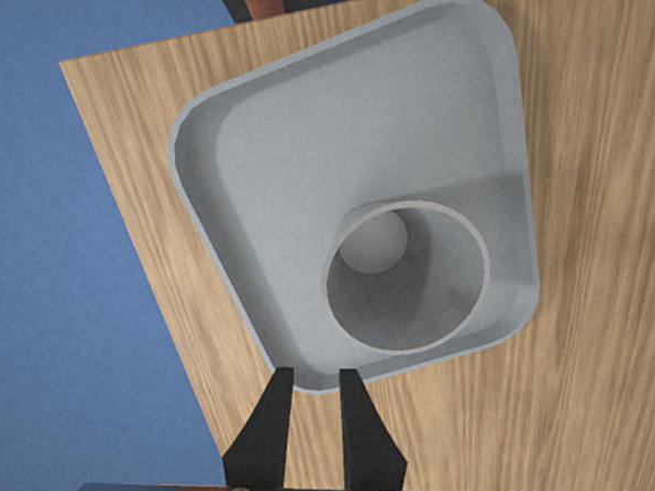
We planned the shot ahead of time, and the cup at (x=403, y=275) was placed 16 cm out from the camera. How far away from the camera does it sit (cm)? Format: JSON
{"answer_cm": 16}
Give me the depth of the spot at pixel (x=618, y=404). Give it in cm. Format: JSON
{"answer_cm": 22.7}
